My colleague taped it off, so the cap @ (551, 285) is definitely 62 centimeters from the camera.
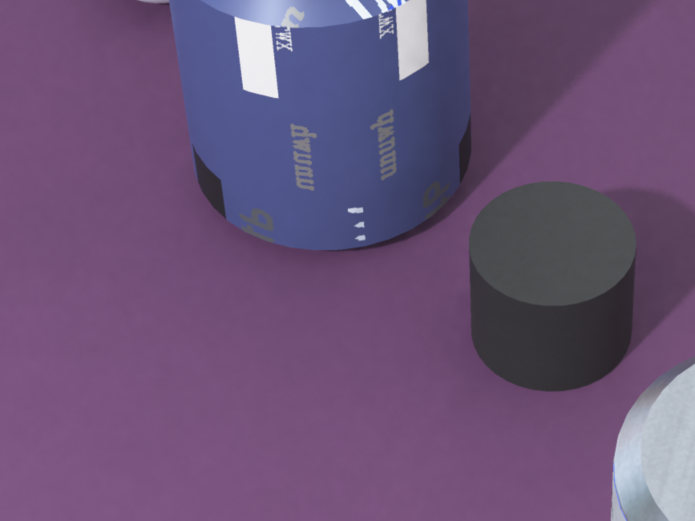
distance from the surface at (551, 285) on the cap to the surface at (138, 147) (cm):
15
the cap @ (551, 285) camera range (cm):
62
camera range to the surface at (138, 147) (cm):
71
